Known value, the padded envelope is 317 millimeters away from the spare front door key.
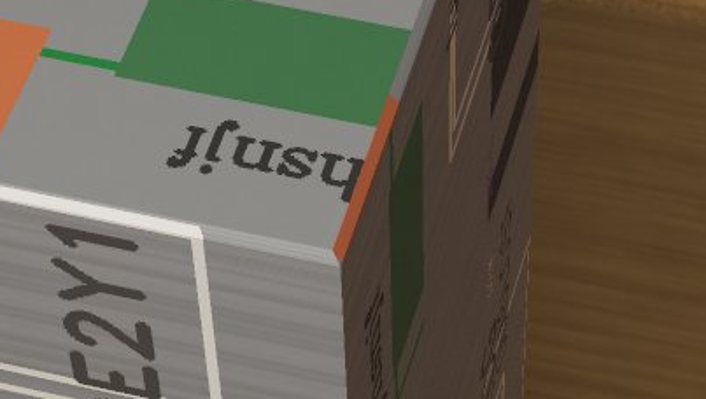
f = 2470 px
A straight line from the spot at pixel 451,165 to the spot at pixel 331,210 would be 40 millimeters long.
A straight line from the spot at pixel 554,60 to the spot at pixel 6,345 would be 250 millimeters long.
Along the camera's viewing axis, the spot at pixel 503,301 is 274 millimeters out.
